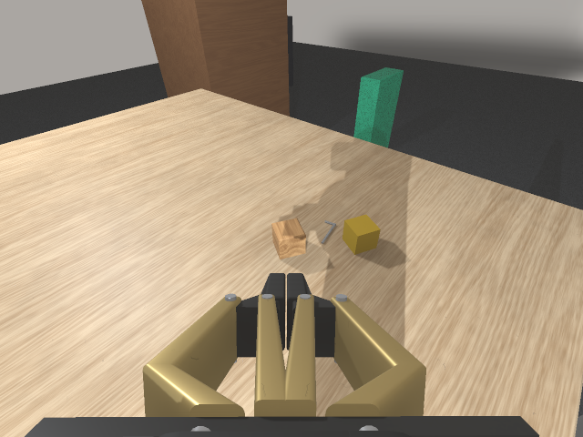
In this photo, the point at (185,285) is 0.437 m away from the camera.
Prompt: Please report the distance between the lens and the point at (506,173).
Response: 2.206 m

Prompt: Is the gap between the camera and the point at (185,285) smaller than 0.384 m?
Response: nope

